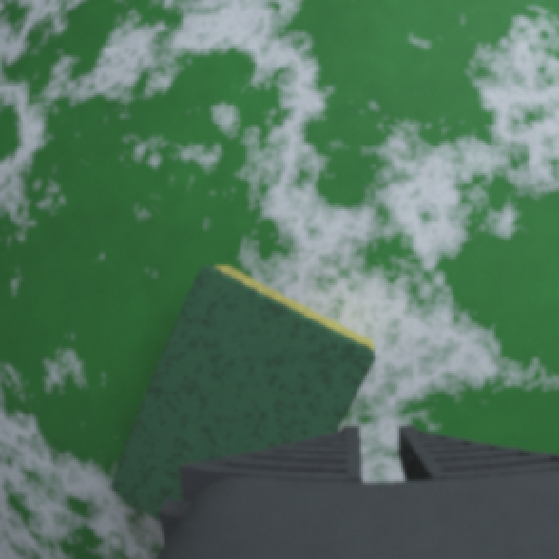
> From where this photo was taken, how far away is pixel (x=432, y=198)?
Approx. 17 cm
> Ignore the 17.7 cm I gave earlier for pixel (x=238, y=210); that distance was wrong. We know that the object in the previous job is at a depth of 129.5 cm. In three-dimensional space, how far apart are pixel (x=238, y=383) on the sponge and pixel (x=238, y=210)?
Approx. 6.9 cm
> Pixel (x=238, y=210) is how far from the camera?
Approx. 18.5 cm
